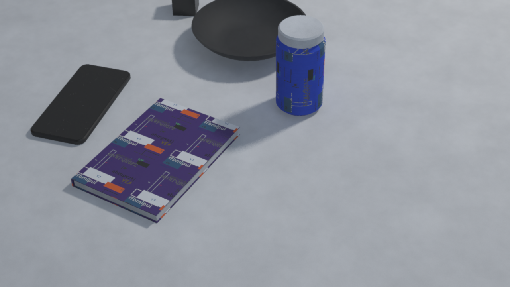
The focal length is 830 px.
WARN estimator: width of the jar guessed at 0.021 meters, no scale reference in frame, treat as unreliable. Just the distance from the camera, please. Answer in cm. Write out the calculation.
True size ≈ 6.0 cm
Edges: (276, 65), (324, 65)
Size in the image = 324 - 276 = 48 px
Distance = focal length * true size / size in the image = 830 * 6.0 / 48 = 103.8 cm
